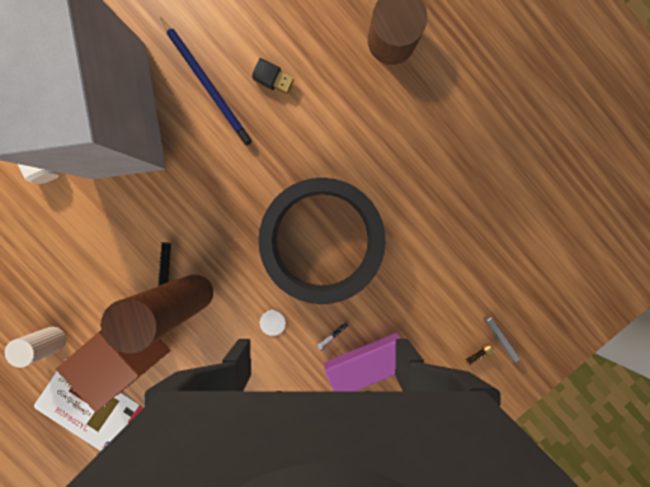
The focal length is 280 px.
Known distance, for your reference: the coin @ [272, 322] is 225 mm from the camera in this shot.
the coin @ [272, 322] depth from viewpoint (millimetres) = 225
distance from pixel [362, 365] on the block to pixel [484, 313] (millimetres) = 106
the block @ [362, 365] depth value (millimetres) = 214
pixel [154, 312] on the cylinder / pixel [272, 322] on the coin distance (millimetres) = 93
